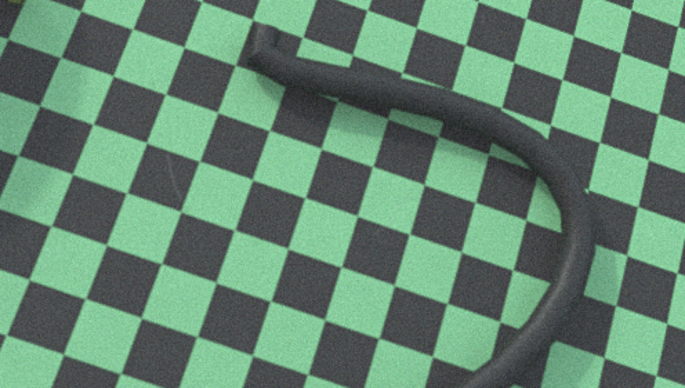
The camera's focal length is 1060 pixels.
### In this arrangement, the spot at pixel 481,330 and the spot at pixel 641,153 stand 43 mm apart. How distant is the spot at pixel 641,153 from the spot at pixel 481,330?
43 mm

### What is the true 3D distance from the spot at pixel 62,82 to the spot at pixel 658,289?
roughly 102 mm

